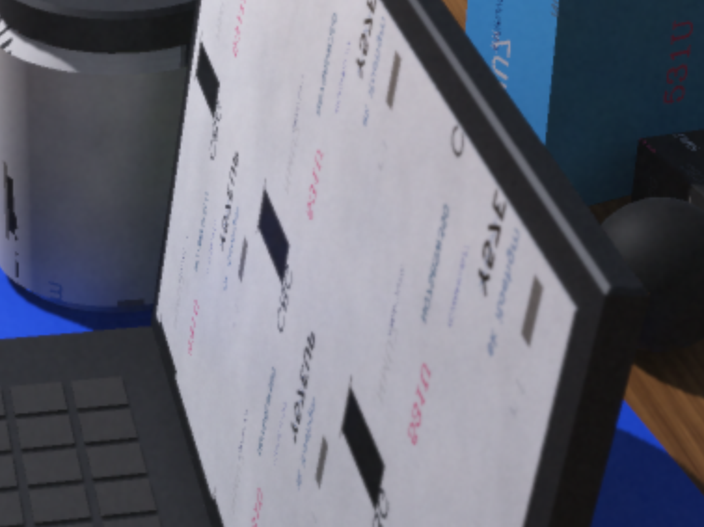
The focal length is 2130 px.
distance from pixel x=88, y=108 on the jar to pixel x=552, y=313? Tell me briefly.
Approximately 357 mm.
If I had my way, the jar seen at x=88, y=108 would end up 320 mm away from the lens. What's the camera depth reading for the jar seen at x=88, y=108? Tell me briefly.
698 mm from the camera.
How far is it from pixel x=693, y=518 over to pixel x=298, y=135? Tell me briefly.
199 mm
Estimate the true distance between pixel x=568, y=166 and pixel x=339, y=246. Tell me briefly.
About 330 mm.
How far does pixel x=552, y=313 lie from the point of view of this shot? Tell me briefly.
It's roughly 367 mm from the lens.
